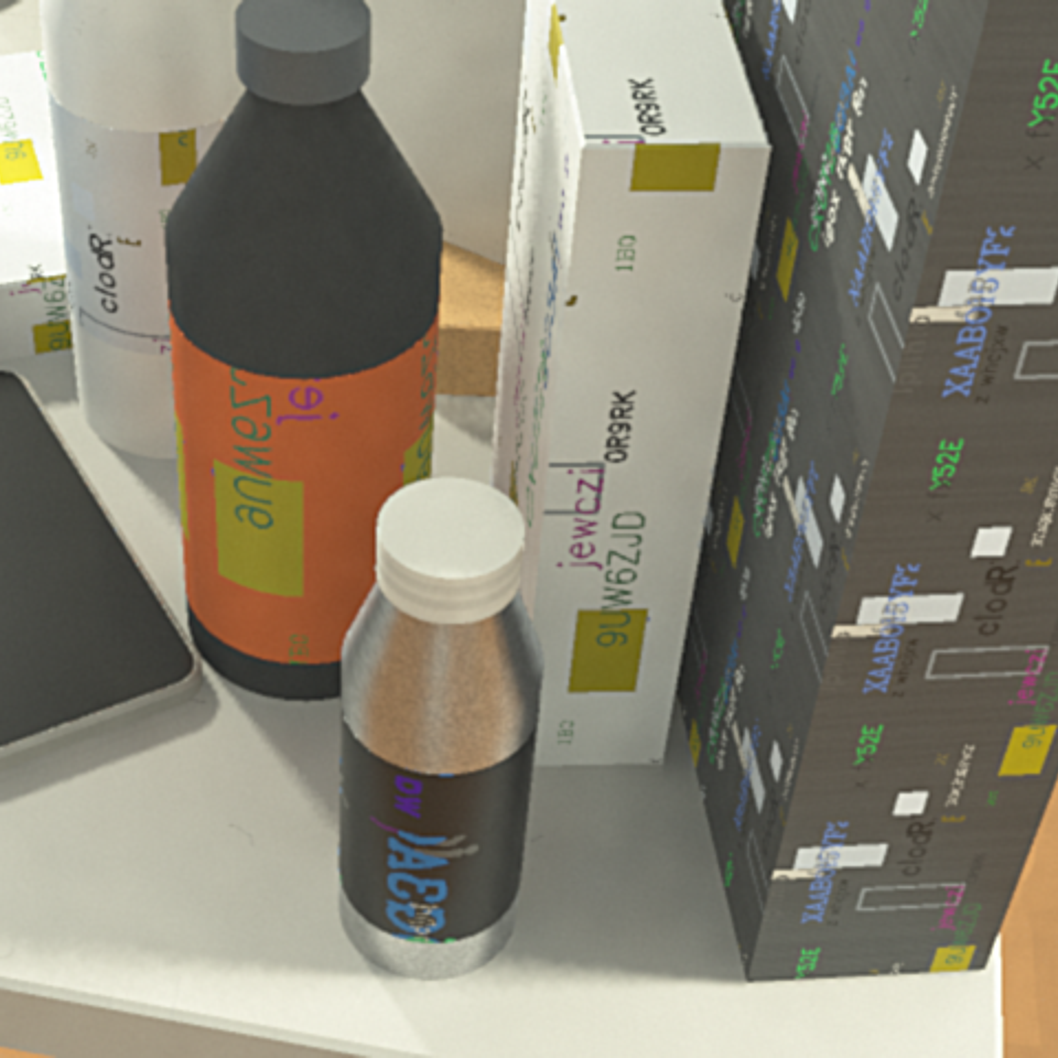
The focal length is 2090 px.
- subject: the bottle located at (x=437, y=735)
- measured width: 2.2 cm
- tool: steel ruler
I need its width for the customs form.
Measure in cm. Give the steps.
Physical size: about 2.2 cm, as given
No estimate is needed, so the answer is 2.2 cm.
